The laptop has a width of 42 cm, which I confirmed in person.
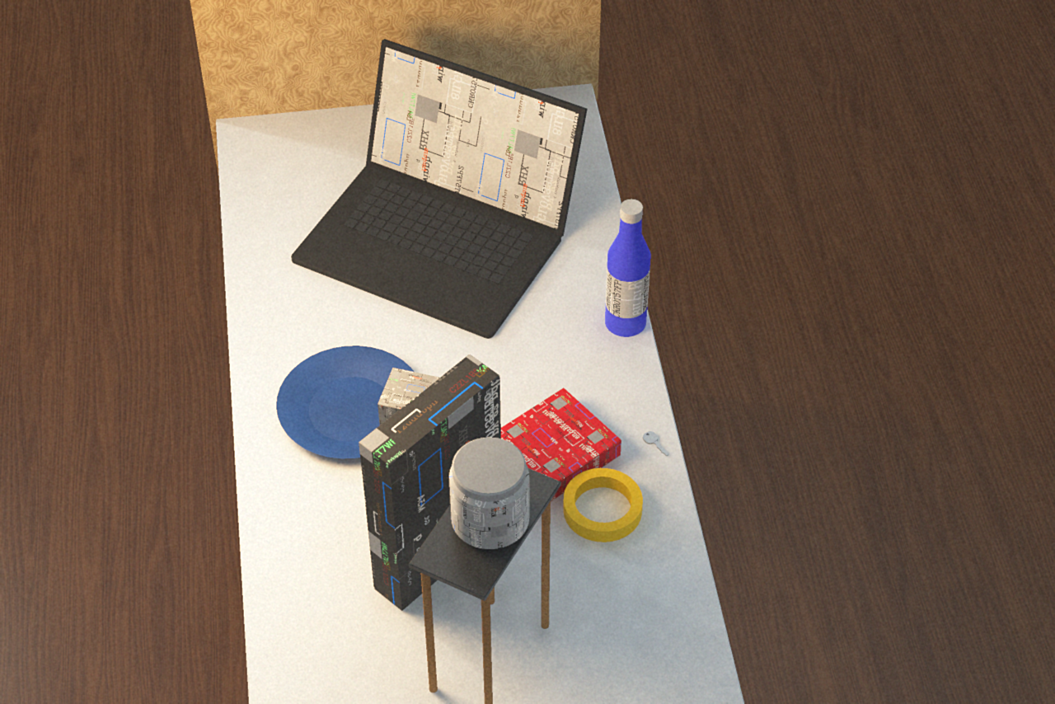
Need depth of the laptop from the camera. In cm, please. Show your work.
Real size = 42.0 cm (given)
Edge pixels: (367, 157), (563, 233)
Size in the image = sqrt((563 - 367)^2 + (233 - 157)^2) = 210 px
Focal length ≈ 2000 px
Distance = focal length * real size / size in the image = 2000 * 42.0 / 210 = 400.0 cm
